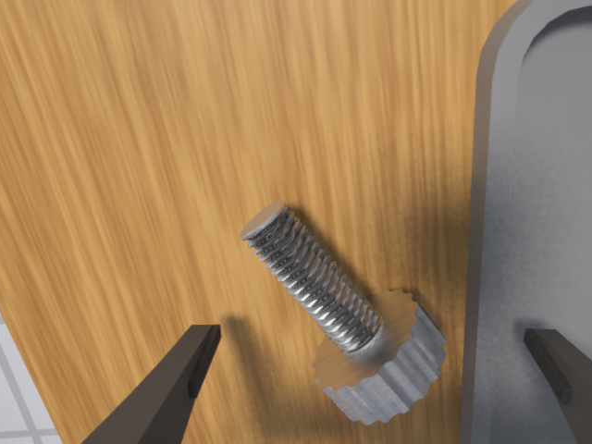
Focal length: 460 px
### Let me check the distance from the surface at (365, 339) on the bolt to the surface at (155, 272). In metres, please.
0.073 meters.

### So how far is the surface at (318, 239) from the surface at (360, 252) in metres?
0.014 meters.

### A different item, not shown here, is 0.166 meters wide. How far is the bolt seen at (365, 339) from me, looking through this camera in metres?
0.127 meters.

